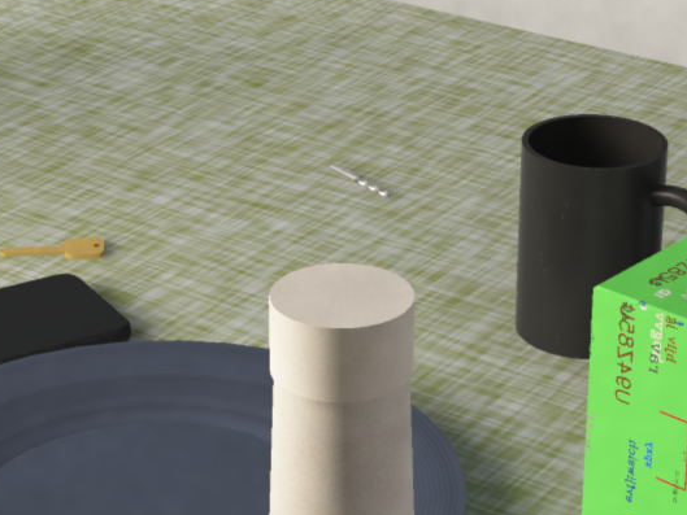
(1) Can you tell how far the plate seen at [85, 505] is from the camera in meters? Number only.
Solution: 0.97
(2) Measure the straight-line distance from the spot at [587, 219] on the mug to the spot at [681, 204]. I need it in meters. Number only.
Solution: 0.043
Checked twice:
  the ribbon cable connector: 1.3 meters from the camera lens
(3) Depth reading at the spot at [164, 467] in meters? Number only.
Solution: 0.998
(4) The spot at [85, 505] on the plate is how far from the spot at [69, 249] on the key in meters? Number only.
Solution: 0.251
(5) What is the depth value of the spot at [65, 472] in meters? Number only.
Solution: 0.994
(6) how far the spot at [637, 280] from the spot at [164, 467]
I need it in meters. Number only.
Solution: 0.374
